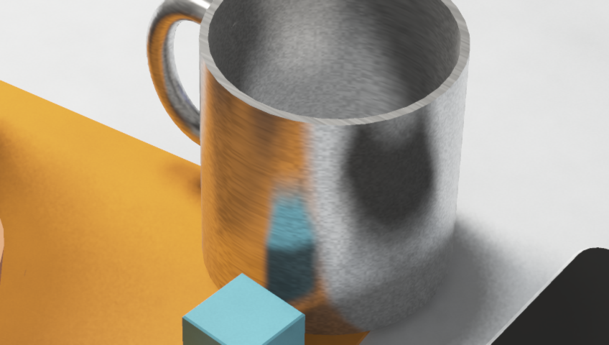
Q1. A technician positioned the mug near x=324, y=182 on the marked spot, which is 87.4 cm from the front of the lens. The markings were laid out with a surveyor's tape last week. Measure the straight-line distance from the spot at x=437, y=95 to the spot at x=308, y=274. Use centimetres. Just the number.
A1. 9.4

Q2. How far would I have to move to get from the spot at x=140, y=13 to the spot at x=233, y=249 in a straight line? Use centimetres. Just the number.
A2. 20.8

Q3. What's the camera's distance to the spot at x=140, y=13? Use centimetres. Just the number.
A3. 109.1

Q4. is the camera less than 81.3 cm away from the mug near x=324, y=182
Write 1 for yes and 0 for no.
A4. 0

